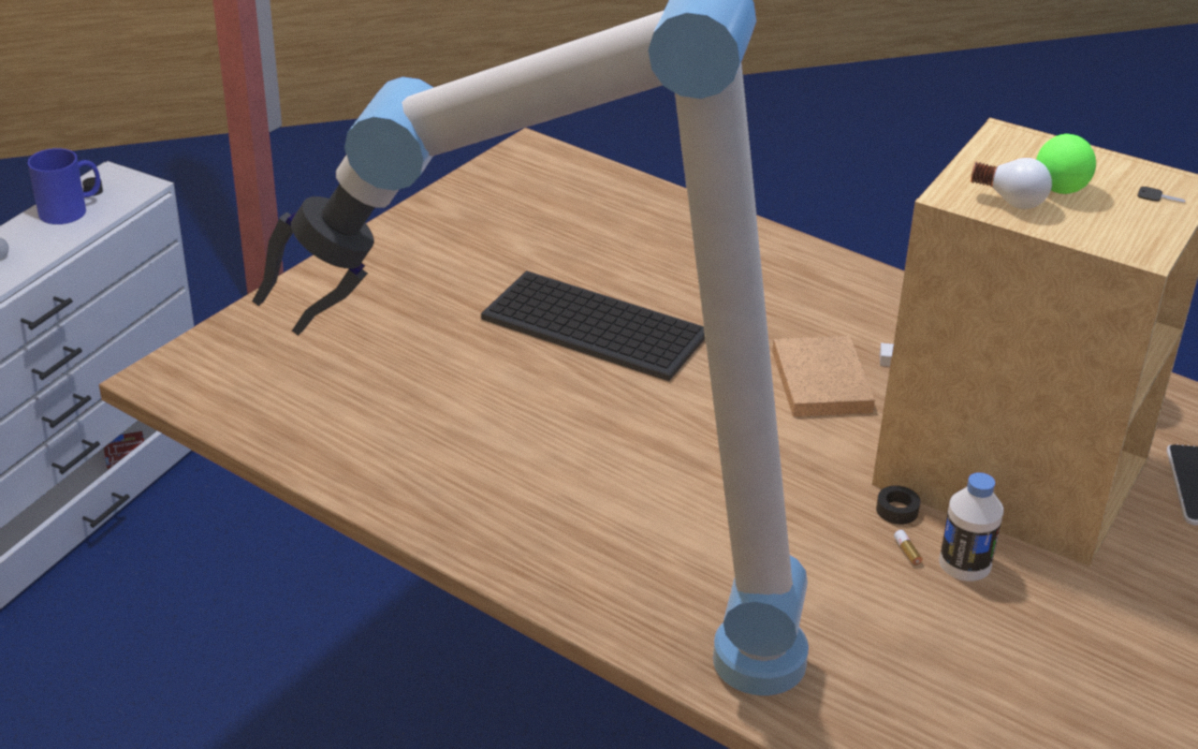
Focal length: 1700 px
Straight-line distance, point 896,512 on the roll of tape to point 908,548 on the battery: 0.06 meters.
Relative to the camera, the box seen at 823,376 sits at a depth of 2.31 meters.
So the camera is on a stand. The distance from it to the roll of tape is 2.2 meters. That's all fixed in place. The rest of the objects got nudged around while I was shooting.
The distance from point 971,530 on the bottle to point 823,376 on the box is 0.42 meters.
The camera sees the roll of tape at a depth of 2.2 meters.
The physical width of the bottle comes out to 0.06 meters.
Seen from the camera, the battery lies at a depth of 2.15 meters.
